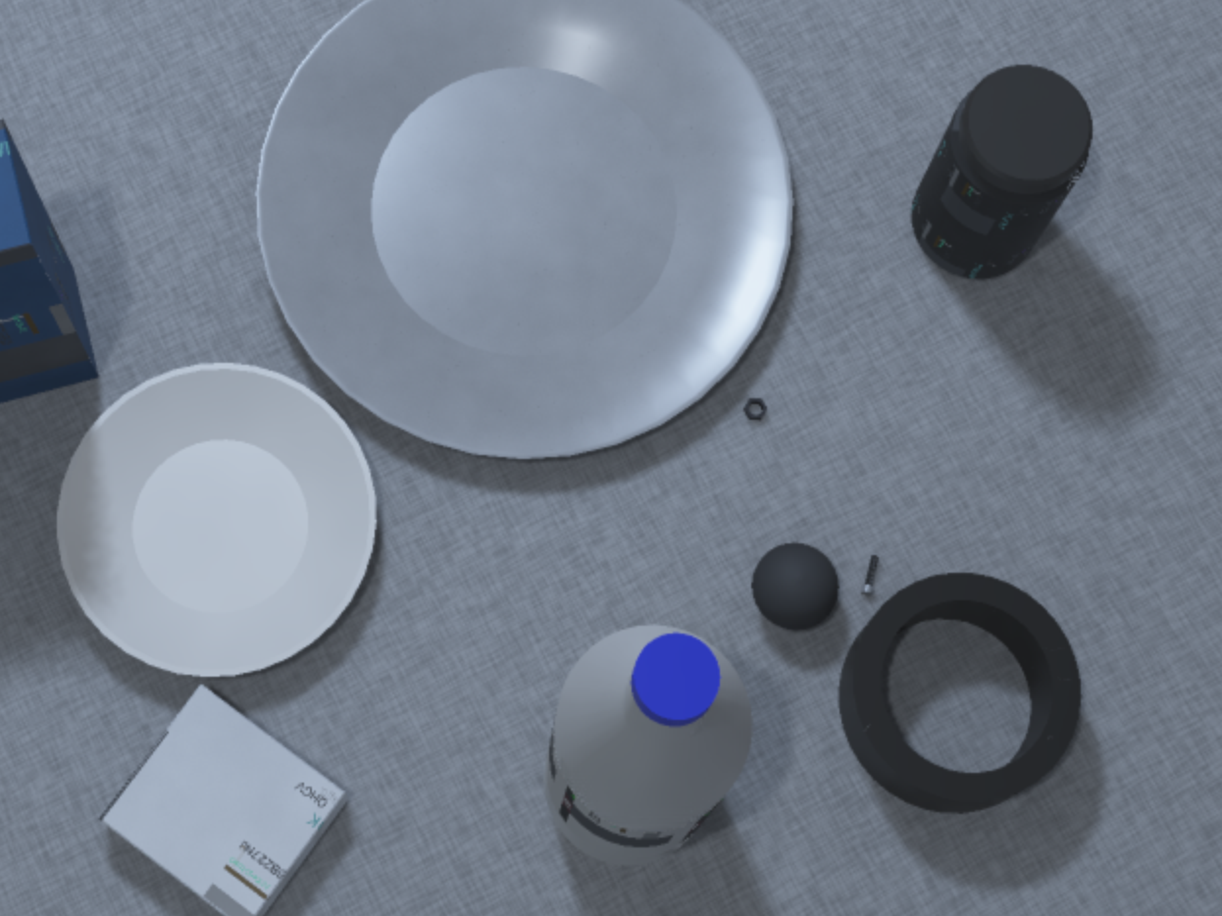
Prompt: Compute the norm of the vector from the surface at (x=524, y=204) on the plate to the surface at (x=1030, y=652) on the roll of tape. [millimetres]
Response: 319 millimetres

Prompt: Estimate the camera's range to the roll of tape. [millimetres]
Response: 1173 millimetres

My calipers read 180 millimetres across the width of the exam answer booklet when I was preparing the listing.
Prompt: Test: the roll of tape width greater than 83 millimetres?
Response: yep

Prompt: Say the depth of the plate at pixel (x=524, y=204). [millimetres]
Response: 1269 millimetres

